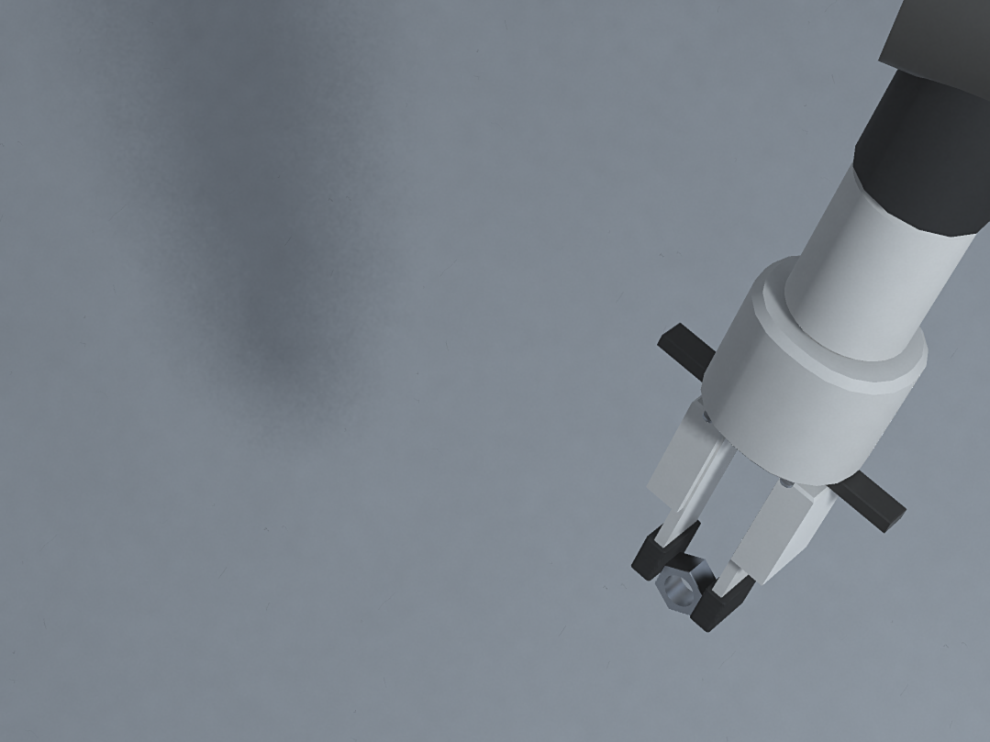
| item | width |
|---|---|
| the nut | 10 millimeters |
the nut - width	10 millimeters
